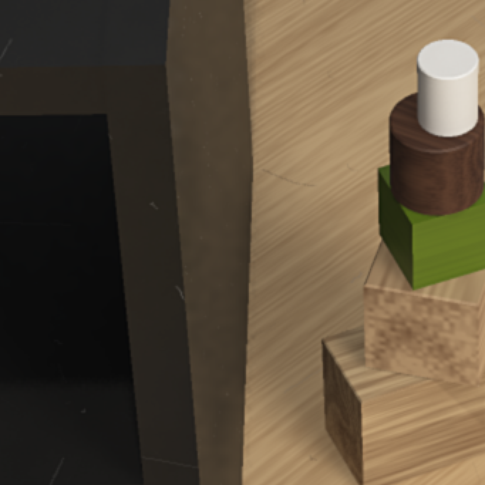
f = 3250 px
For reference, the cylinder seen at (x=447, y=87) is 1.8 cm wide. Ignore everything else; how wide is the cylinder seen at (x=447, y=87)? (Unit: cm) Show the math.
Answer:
Actual span ≈ 1.8 cm (as stated)
So the width is 1.8 cm.
